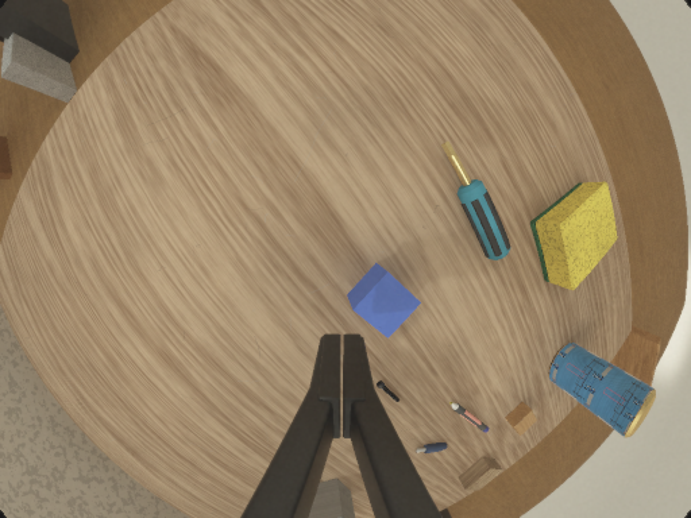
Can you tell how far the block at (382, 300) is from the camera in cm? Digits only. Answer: 15.3
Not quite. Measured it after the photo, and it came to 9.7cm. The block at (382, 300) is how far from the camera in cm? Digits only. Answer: 9.7
